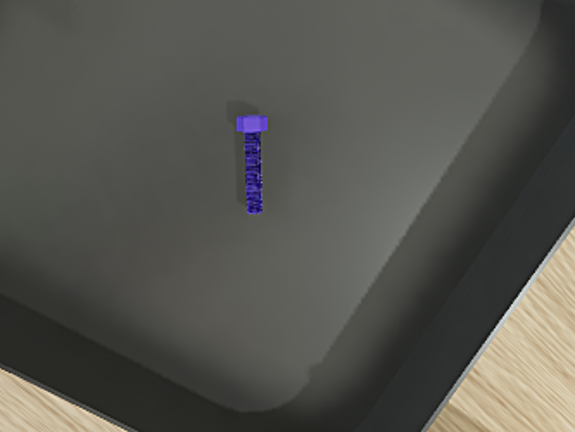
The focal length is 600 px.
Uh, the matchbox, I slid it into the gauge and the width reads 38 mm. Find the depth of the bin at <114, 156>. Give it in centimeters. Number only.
28.3
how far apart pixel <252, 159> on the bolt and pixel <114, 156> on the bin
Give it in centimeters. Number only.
6.7
